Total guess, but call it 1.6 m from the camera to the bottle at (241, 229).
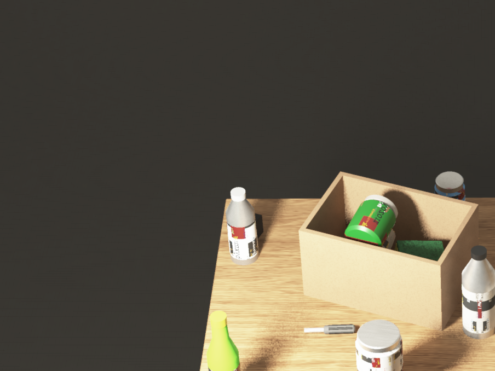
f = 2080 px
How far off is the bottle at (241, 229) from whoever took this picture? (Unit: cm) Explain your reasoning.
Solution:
Real size ≈ 5.8 cm
Opposite edges: (227, 227), (255, 224)
Size in pixels = sqrt((255 - 227)^2 + (227 - 224)^2) = 28 px
Distance = focal length * real size / size in pixels = 2080 * 5.8 / 28 = 430.9 cm
